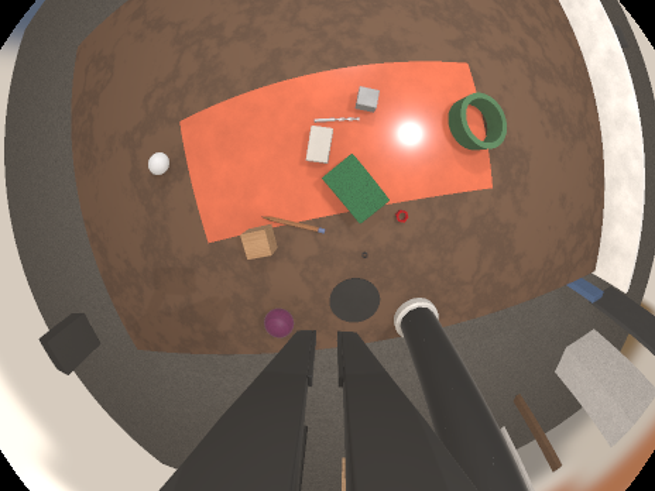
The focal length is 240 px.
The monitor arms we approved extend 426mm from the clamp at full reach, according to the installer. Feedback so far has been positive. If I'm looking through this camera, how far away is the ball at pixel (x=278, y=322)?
400mm.
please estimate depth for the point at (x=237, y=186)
382mm.
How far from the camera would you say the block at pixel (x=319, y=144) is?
332mm.
